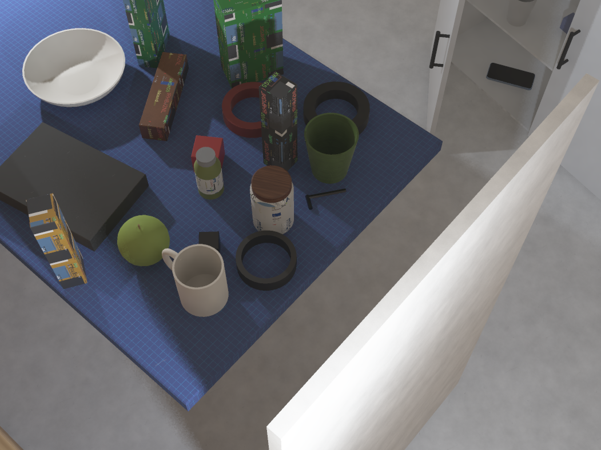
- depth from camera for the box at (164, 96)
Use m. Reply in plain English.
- The range from the camera to the box at (164, 96) is 1.394 meters.
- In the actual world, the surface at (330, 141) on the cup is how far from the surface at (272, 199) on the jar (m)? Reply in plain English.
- Straight-line distance, the surface at (330, 141) on the cup to the surface at (272, 199) on the jar: 0.201 meters.
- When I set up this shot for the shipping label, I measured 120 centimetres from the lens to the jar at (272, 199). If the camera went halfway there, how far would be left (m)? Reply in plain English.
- Going by the figure you gave, it's 0.6 meters.
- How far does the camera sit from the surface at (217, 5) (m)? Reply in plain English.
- Seen from the camera, the surface at (217, 5) lies at a depth of 1.33 meters.
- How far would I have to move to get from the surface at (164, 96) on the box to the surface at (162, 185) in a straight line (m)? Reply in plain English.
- The 3D distance between the surface at (164, 96) on the box and the surface at (162, 185) comes to 0.164 meters.
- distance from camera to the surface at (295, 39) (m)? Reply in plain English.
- The surface at (295, 39) sits 2.674 meters from the camera.
